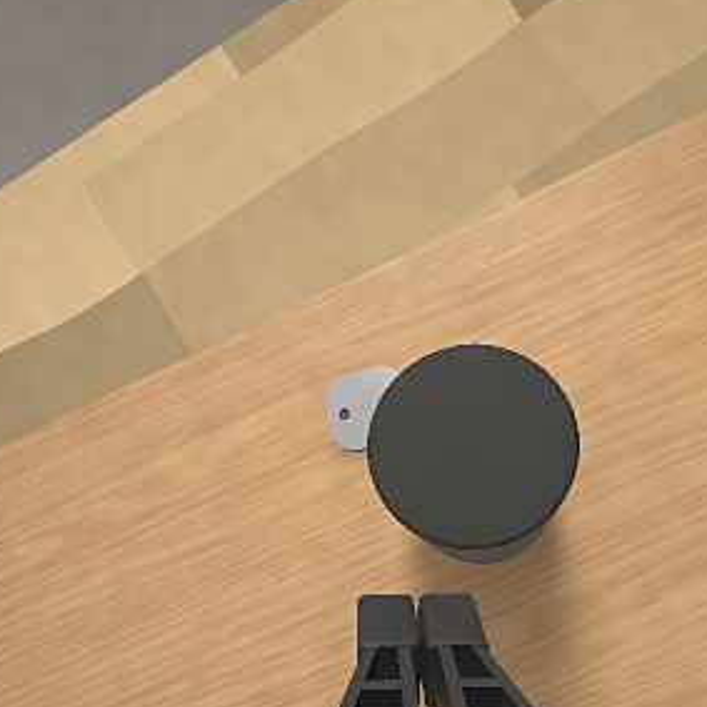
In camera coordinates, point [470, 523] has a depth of 14cm.
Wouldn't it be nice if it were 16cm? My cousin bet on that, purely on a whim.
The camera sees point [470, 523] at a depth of 14cm.
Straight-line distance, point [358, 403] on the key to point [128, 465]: 9cm.
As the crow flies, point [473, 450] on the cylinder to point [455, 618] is 5cm.
